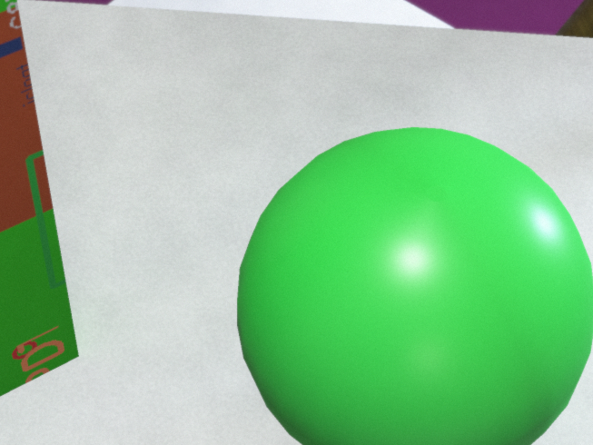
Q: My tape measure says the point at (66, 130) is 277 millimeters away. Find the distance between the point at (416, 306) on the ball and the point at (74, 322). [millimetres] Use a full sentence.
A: The straight-line distance between the point at (416, 306) on the ball and the point at (74, 322) is 84 millimeters.
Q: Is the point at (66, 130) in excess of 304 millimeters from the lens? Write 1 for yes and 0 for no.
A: 0
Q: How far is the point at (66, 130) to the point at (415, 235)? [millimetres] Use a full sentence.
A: The distance from the point at (66, 130) to the point at (415, 235) is 110 millimeters.
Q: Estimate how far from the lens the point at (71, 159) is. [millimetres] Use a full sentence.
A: The point at (71, 159) is at a depth of 272 millimeters.
